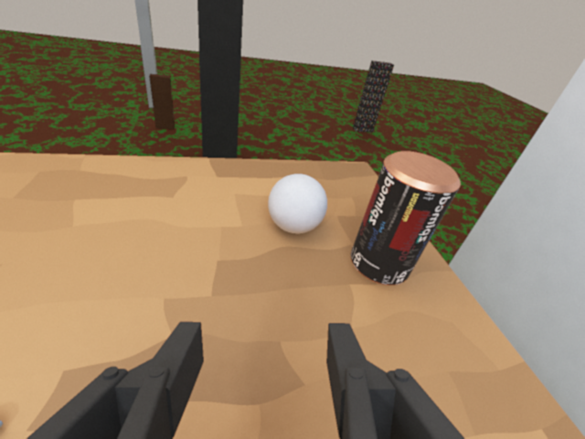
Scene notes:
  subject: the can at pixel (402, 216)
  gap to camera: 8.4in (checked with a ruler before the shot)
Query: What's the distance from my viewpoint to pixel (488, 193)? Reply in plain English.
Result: The depth is 69.2in.
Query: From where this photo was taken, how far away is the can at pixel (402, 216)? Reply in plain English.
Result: 8.4in, as you mentioned.
